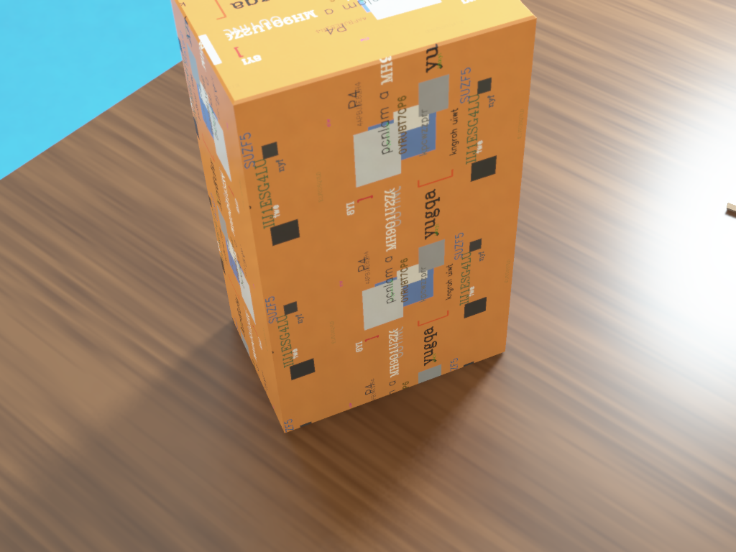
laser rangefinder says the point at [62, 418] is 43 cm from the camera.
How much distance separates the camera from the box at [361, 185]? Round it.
34 cm

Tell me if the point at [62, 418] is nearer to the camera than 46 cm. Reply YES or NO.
YES

